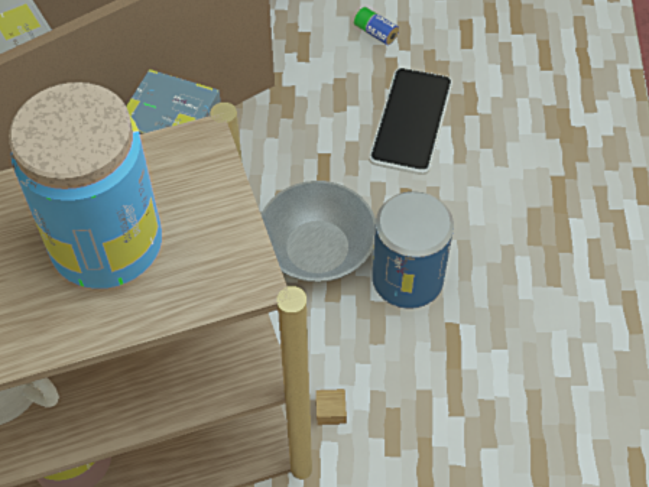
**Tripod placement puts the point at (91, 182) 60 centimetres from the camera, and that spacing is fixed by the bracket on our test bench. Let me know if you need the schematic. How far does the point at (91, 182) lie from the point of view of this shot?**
60 centimetres

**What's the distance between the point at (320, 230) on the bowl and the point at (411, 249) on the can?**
15.4 centimetres

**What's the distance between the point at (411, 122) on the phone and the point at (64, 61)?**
37.6 centimetres

